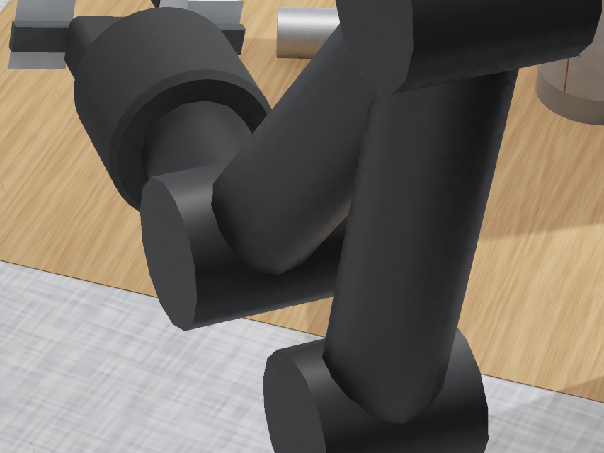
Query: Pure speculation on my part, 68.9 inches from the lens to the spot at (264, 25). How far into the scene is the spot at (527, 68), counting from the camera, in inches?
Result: 53.9
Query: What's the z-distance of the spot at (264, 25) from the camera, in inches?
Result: 54.9
